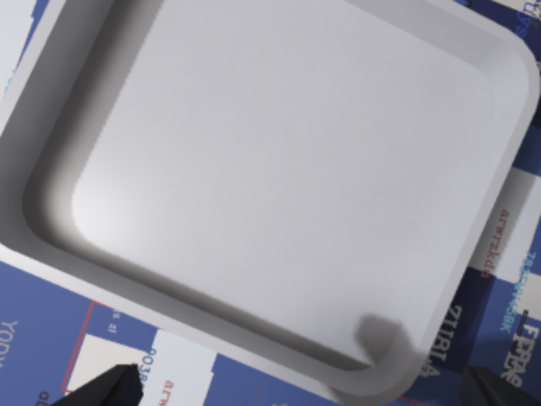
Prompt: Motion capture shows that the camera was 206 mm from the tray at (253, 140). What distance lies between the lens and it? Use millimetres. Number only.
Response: 206

